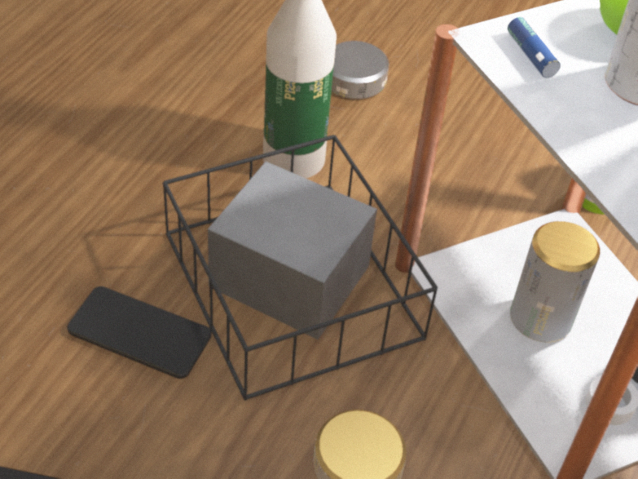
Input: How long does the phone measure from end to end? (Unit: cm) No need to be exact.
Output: About 14 cm.
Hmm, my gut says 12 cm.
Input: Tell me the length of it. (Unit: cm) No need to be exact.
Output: About 14 cm.
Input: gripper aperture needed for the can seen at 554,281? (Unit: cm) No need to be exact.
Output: About 6 cm.
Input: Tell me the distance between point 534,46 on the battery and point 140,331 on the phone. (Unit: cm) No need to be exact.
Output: About 49 cm.
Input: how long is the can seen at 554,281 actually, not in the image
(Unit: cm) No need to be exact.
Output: About 13 cm.
